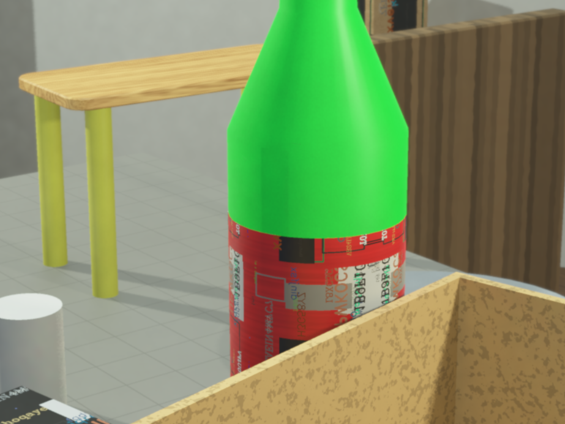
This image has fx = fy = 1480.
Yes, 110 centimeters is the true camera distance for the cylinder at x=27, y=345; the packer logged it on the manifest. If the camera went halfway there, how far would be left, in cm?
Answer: 55 centimeters
